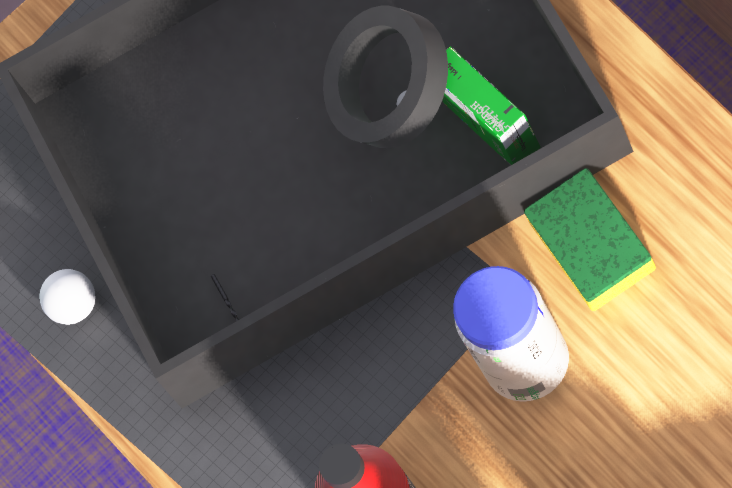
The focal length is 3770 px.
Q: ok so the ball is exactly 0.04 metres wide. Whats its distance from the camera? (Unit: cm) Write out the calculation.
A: Real size = 4.0 cm (your figure)
Edges: (48, 316), (86, 278)
Size in the image = sqrt((86 - 48)^2 + (316 - 278)^2) = 54 px
Depth = focal length * real size / size in the image = 3770 * 4.0 / 54 = 279.3 cm
